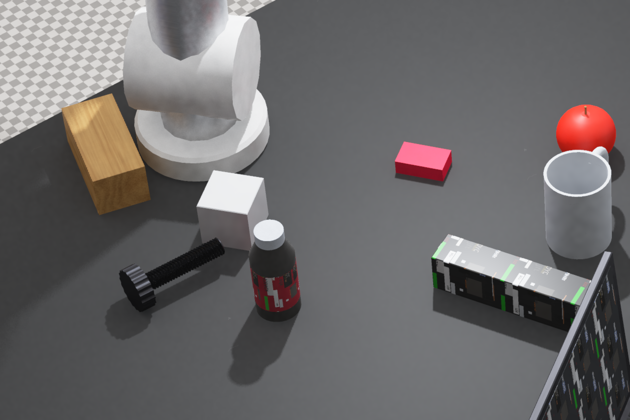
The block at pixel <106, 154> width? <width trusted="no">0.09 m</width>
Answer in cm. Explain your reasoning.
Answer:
Distance from the camera ~ 295.7 cm
Edge pixels: (78, 165), (133, 142)
Size in pixels = sqrt((133 - 78)**2 + (165 - 142)**2) = 60 px
Focal length ~ 2780 px
True size = distance from the camera * size in pixels / focal length = 295.7 * 60 / 2780 = 6.4 cm
